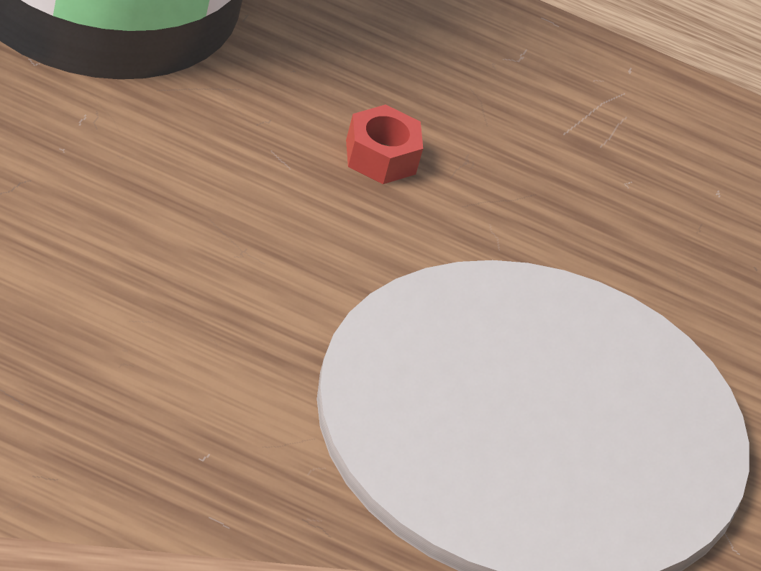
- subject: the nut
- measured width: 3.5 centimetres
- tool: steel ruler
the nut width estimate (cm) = 3.5
